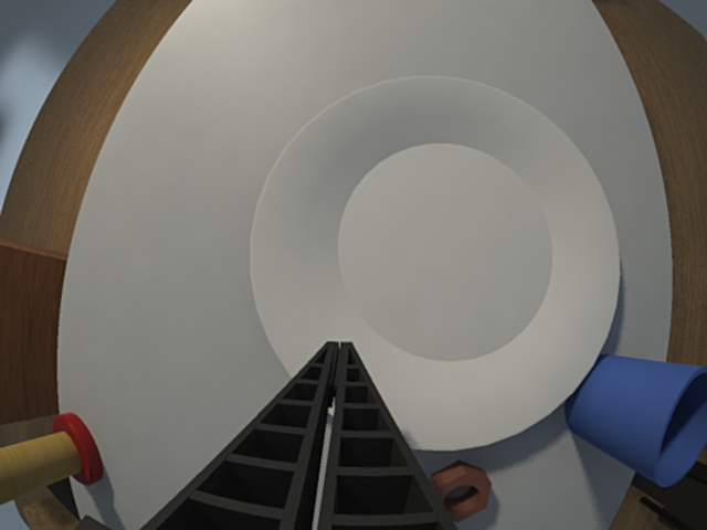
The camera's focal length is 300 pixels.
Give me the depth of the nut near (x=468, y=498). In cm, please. 15.2
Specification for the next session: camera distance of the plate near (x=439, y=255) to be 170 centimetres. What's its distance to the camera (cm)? 18.6
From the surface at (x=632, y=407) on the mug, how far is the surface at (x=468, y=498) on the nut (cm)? 12.4
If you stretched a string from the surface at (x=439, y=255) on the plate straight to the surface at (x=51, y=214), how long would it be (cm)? 272.5
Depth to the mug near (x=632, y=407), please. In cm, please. 9.6
